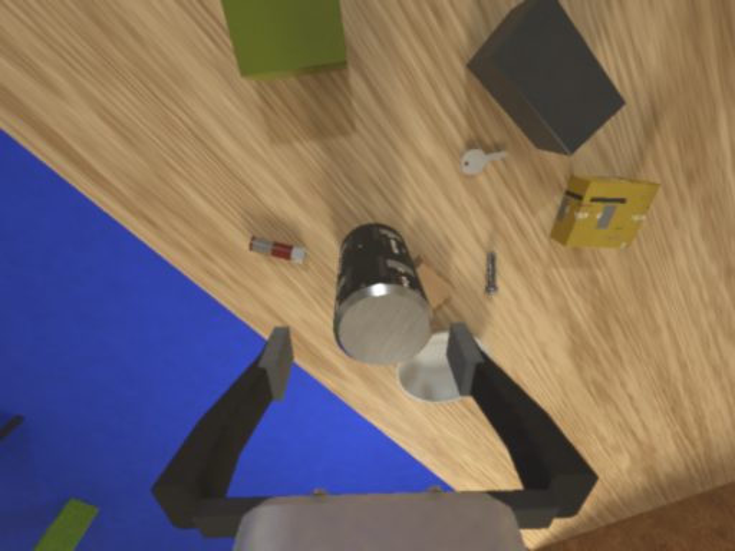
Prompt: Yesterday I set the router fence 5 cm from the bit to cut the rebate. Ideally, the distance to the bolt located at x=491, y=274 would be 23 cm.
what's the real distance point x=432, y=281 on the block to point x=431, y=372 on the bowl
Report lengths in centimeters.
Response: 14

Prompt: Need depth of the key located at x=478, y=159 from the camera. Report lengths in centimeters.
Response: 26

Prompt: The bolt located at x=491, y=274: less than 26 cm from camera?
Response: no

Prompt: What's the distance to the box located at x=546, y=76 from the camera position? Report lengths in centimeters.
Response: 19

